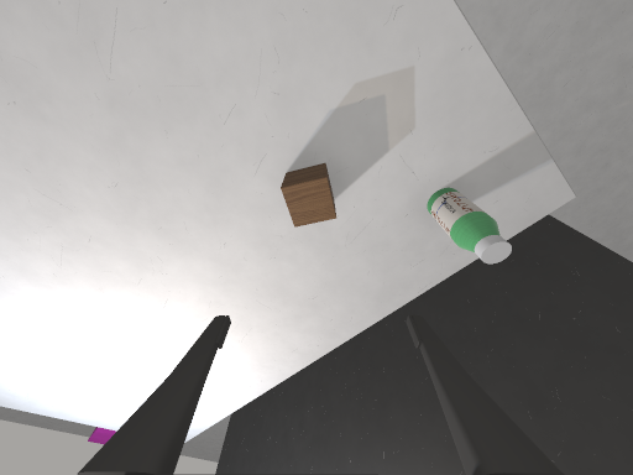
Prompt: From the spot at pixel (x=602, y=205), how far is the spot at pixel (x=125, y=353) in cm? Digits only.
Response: 186.6

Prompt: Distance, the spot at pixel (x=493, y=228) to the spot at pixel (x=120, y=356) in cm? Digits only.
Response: 86.2

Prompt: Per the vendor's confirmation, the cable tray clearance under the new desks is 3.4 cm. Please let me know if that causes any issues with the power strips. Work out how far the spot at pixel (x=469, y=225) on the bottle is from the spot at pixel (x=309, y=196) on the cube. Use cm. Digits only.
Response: 18.9

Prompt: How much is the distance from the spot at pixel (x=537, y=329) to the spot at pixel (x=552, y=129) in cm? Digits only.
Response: 82.4

